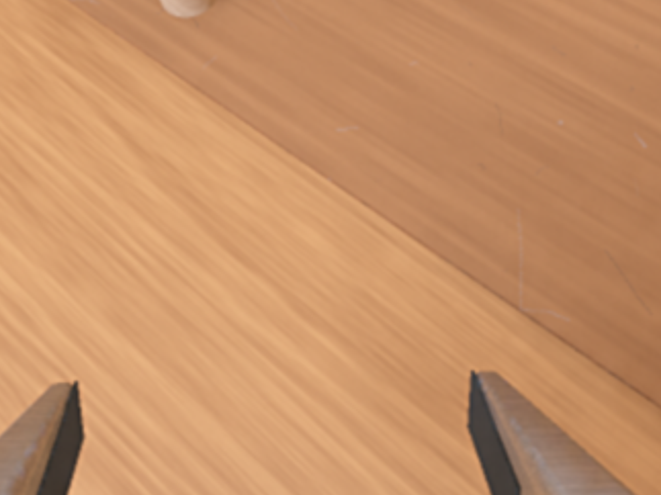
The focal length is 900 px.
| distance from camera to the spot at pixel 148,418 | 0.275 meters. |
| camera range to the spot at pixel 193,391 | 0.276 meters. |
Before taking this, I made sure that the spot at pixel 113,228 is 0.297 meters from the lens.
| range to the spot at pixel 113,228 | 0.297 meters. |
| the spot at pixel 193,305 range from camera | 0.281 meters. |
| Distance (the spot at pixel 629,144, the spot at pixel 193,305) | 0.143 meters. |
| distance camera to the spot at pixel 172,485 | 0.26 meters. |
